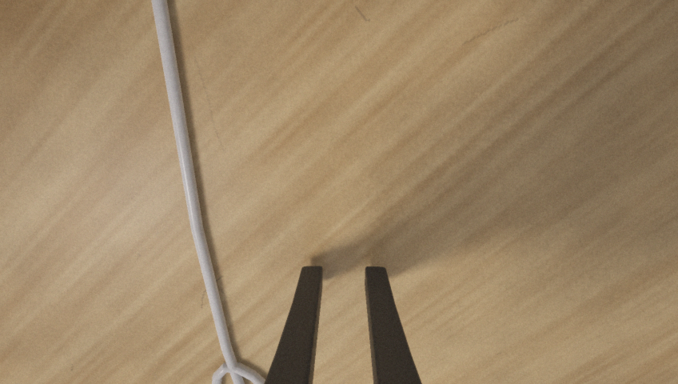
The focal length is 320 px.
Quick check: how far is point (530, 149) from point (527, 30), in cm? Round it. Close to 3cm.
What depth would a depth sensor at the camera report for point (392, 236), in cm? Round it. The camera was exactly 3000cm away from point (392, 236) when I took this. I think there's been a mix-up: it looks like 10cm, not 3000cm.
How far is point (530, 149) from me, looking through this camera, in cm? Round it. It's about 9cm away.
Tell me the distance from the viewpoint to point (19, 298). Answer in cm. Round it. Close to 10cm.
